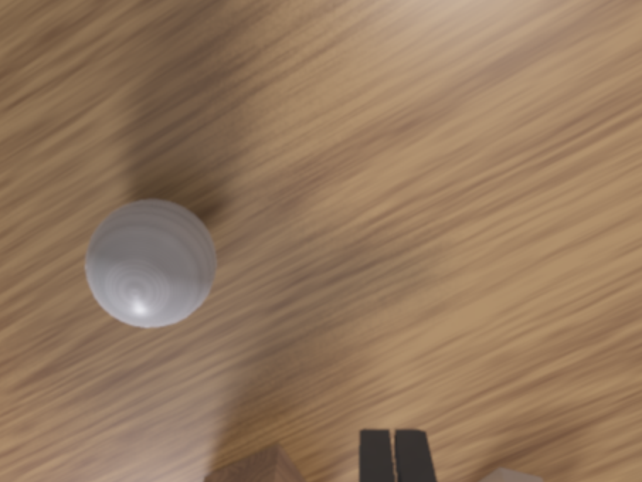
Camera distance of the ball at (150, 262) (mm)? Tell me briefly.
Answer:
The ball at (150, 262) sits about 219 mm away.
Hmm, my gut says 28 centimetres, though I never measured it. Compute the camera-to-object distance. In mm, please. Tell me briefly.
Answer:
Somewhere near 219 mm.
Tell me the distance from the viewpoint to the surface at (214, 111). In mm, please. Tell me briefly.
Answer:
Maybe 241 mm.
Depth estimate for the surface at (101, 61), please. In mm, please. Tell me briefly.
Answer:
It's 235 mm away.
